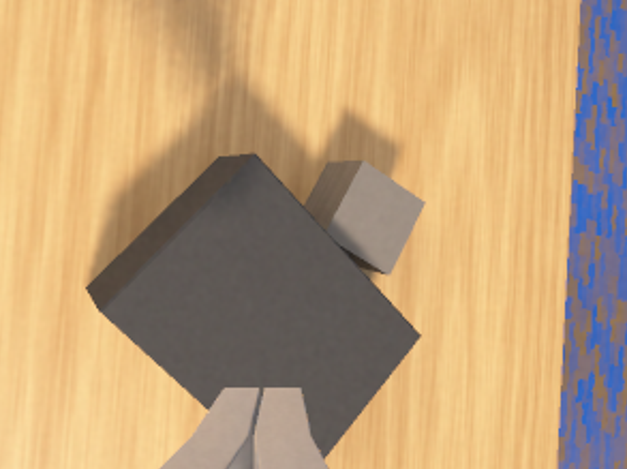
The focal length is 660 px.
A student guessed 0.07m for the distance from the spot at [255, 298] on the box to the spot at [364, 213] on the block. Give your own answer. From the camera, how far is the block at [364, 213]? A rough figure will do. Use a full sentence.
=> Along the camera's viewing axis, the block at [364, 213] is 0.23m out.
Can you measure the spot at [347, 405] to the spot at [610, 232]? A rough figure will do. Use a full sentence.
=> The segment joining the spot at [347, 405] and the spot at [610, 232] has a length of 1.25m.
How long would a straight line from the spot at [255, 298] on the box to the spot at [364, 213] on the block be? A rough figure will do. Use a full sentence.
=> The distance from the spot at [255, 298] on the box to the spot at [364, 213] on the block is 0.05m.
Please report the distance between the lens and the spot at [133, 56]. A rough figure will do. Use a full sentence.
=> The distance between the lens and the spot at [133, 56] is 0.22m.
